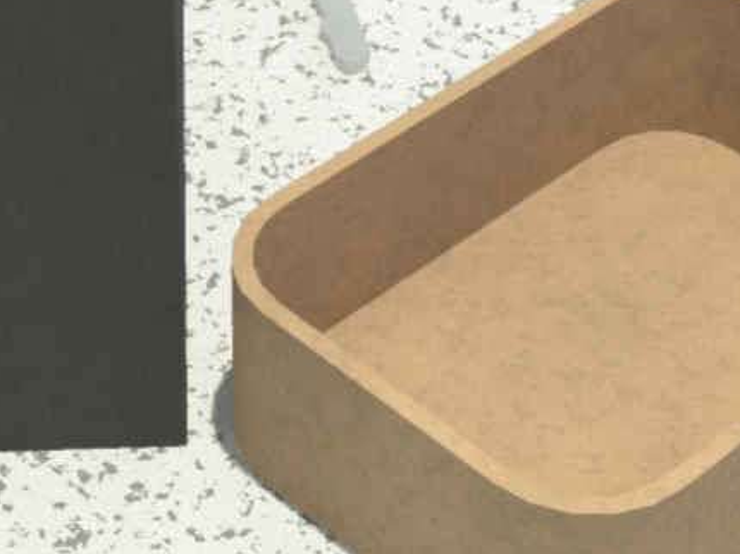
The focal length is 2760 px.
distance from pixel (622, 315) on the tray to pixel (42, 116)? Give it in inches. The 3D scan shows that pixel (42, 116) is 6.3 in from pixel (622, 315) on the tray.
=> 6.3 in
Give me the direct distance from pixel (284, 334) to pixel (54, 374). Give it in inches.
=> around 2.3 in
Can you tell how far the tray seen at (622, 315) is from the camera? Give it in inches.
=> around 25.2 in
